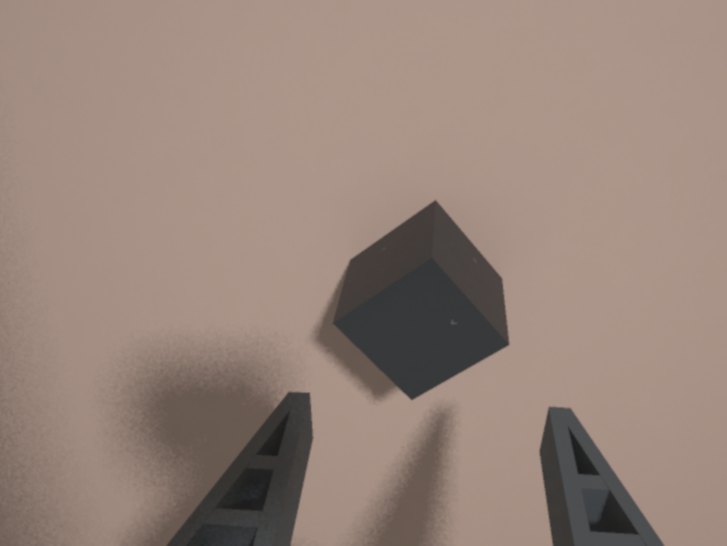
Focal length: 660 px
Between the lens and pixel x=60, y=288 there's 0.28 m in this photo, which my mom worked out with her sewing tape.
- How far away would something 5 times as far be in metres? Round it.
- That would be 1.4 m.
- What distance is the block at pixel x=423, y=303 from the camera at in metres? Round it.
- 0.21 m from the camera.
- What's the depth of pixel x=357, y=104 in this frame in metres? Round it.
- That's 0.22 m.
